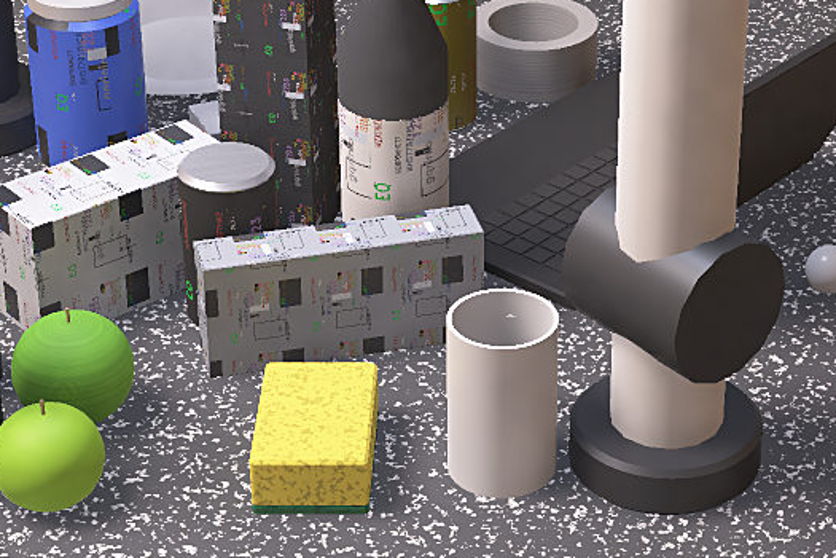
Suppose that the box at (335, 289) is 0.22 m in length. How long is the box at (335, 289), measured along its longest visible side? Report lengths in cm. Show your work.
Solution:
Physical size = 22.0 cm (from the question)
No estimate is needed, so the answer is 22.0 cm.
